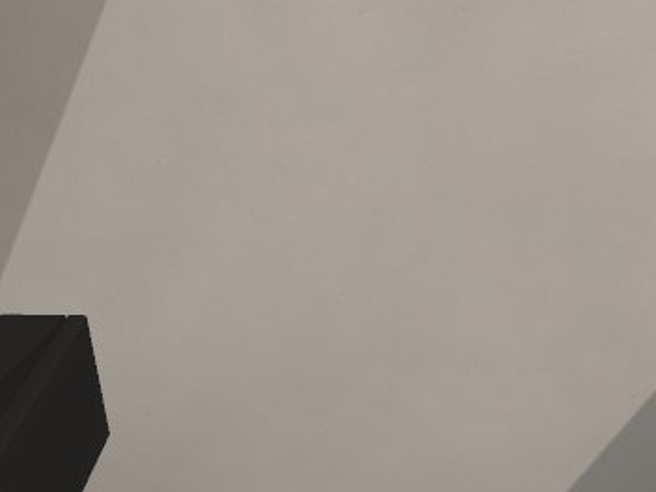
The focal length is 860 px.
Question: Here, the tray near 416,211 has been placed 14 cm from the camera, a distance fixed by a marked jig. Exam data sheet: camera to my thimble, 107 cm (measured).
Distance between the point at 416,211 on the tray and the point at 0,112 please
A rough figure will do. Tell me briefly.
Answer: It comes to 7 cm.

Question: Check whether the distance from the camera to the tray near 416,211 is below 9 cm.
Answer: No

